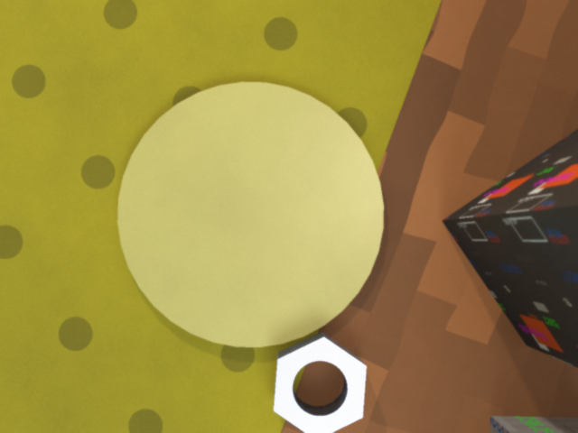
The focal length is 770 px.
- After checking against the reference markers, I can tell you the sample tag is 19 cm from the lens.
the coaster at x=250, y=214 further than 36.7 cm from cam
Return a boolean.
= False
